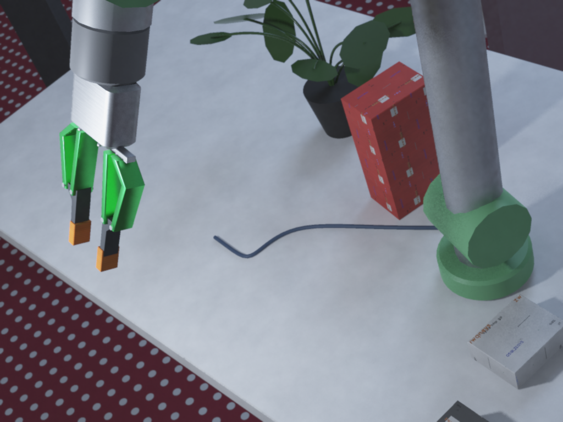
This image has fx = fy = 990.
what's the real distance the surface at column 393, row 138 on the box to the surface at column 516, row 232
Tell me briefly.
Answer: Looks like 8 in.
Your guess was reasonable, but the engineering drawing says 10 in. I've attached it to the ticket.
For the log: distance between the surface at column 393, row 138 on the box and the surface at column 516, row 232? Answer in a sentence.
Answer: You said it's 10 in.
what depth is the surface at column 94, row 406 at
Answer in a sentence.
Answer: It's 124 in away.
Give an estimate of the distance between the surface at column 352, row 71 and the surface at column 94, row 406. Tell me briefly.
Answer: 72 in
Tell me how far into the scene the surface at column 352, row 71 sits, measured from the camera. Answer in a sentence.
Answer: The camera is 67 in from the surface at column 352, row 71.
